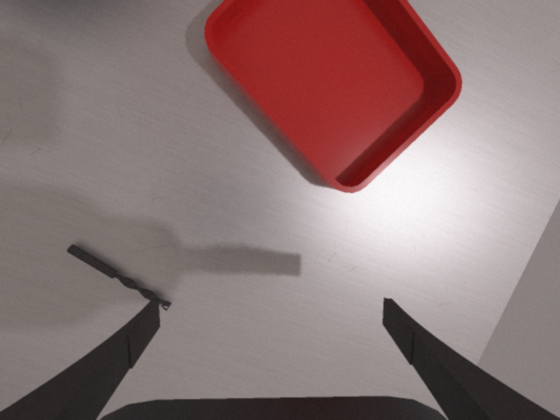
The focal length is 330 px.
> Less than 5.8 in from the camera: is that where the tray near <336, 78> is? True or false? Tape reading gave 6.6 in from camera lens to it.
false
